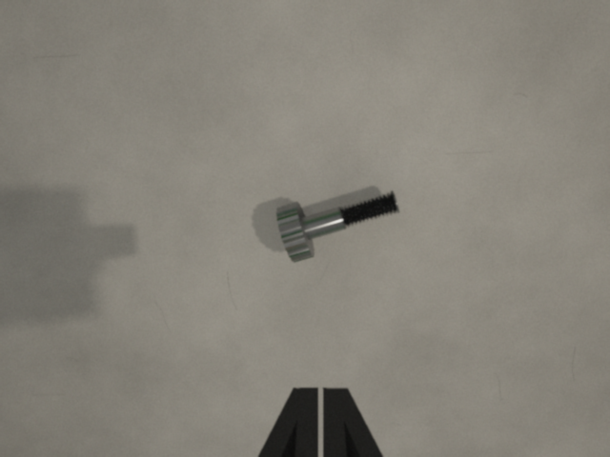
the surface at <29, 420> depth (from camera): 0.24 m
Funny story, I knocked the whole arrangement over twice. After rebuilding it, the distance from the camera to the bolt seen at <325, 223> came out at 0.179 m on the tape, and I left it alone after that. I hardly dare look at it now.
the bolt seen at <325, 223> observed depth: 0.179 m
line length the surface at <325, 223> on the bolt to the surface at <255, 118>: 0.051 m
